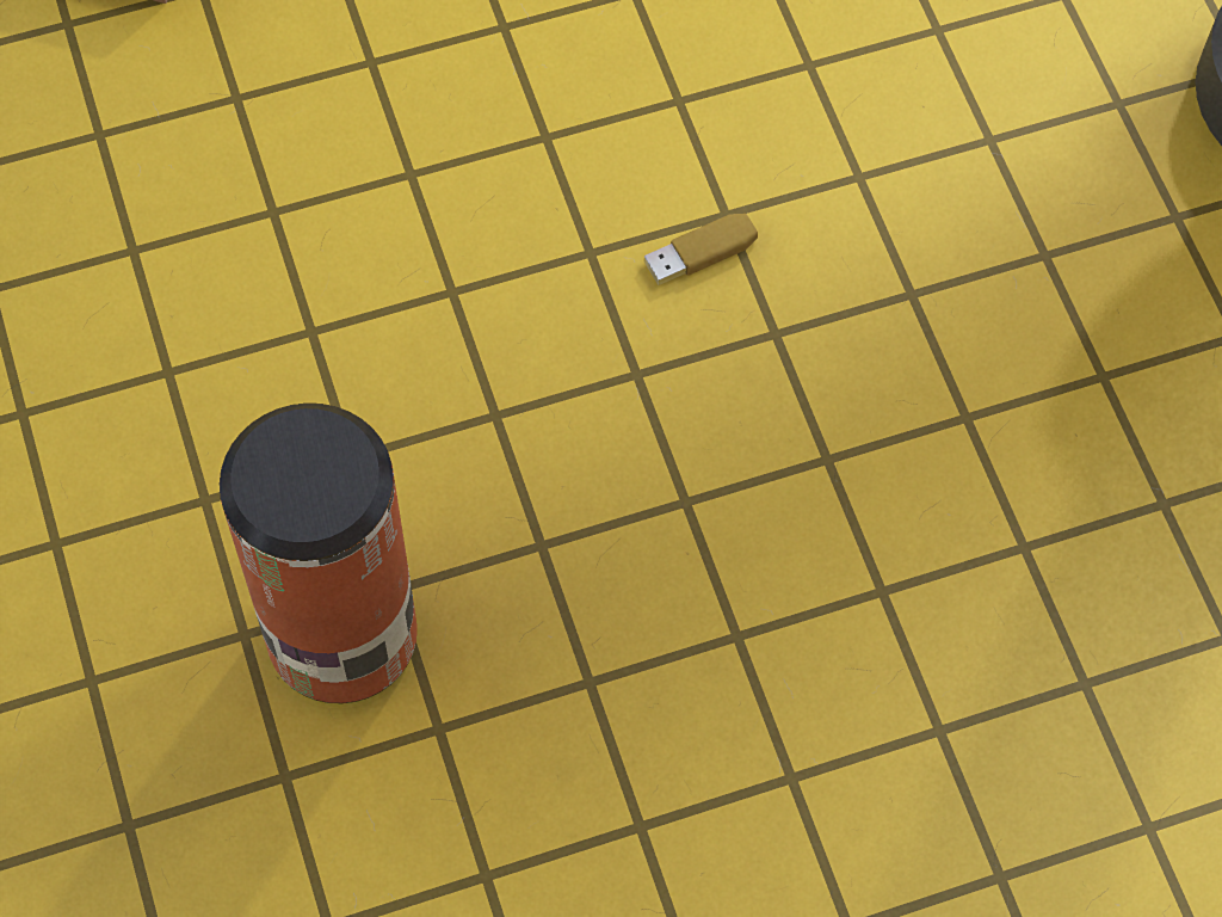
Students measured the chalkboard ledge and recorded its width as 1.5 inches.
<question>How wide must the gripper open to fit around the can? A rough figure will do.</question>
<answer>2 inches wide.</answer>
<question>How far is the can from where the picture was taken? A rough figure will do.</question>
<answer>Estimated at 29 inches.</answer>
